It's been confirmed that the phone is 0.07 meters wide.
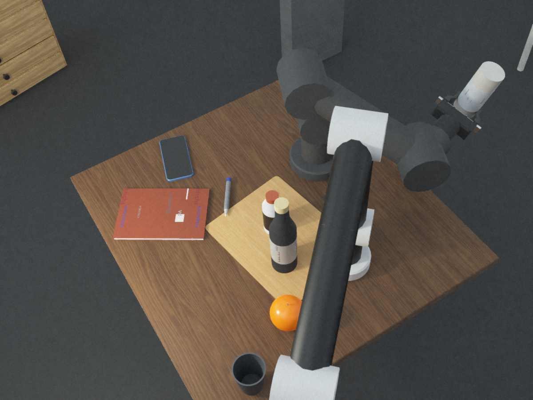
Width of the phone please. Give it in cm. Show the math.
Actual size = 7.0 cm (given)
So the width is 7.0 cm.
